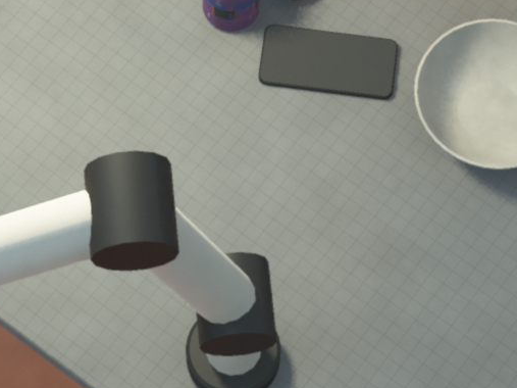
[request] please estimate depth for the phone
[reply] 2.44 meters
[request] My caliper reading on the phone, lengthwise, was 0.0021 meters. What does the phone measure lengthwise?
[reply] 0.0021 meters can't be right. It looks like about 0.15 meters.
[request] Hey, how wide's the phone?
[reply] 0.07 meters
